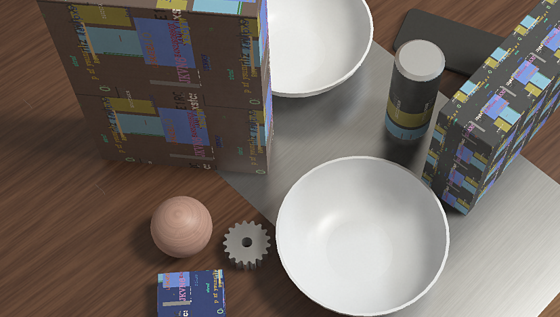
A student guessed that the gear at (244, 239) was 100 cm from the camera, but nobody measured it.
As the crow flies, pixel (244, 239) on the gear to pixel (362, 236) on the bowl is 13 cm.
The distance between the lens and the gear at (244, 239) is 98 cm.
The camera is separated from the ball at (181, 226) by 93 cm.
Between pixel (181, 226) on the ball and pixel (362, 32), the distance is 34 cm.
